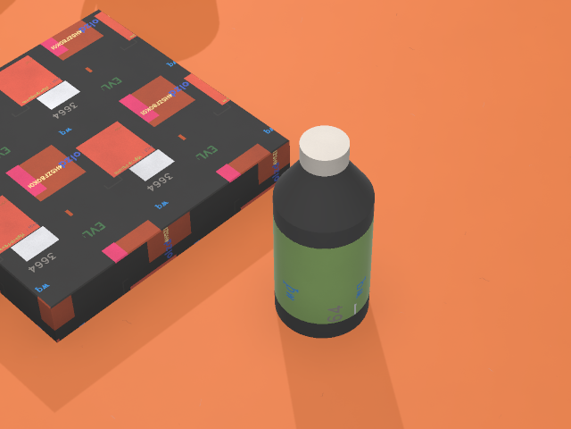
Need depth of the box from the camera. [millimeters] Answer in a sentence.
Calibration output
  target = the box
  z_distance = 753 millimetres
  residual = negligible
The camera is separated from the box by 753 millimetres.
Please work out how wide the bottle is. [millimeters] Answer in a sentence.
The width of the bottle is 46 millimetres.
